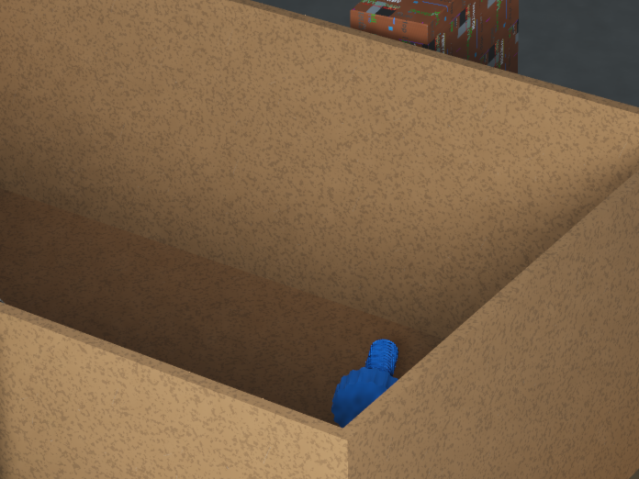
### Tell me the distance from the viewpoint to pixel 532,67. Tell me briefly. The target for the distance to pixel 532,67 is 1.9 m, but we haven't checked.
Close to 3.81 m.

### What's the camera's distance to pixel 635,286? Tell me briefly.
Depth: 1.63 m.

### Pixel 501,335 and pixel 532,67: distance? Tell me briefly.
Somewhere around 2.34 m.

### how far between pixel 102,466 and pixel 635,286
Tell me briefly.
About 0.36 m.

